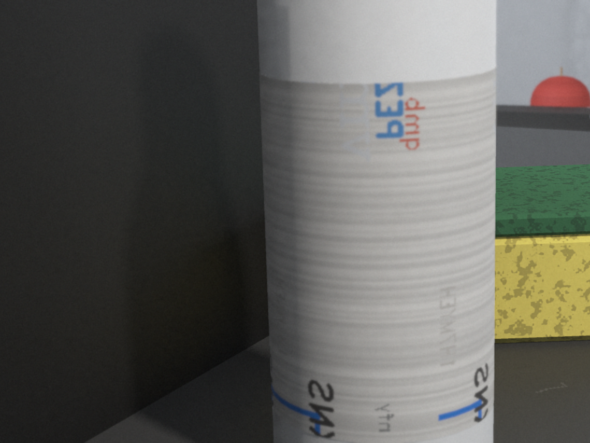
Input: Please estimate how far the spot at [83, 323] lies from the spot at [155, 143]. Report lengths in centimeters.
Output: 4.7
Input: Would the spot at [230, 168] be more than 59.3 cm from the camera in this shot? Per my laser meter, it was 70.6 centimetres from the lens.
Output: yes
